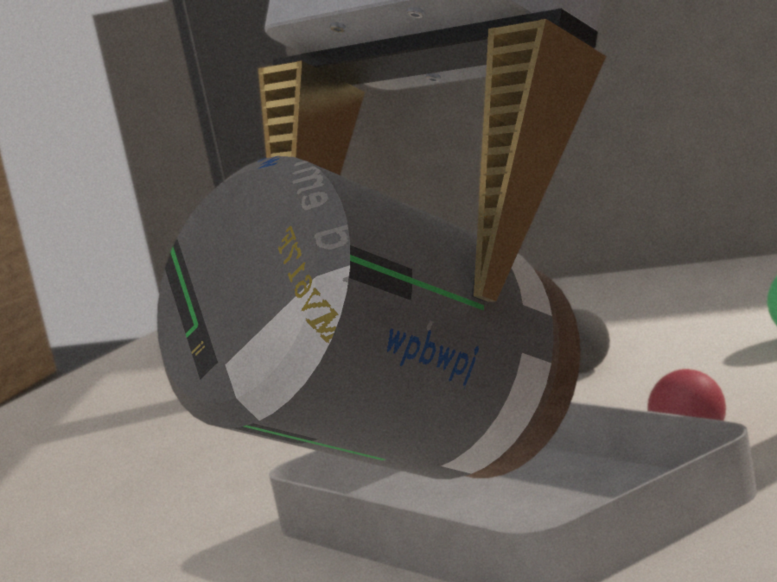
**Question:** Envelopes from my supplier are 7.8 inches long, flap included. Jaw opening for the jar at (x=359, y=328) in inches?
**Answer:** About 3 inches

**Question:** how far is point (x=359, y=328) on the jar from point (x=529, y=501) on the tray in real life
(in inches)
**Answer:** About 25.9 inches

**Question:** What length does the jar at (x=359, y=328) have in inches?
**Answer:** About 5.2 inches

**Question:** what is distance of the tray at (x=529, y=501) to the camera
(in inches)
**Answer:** About 42 inches

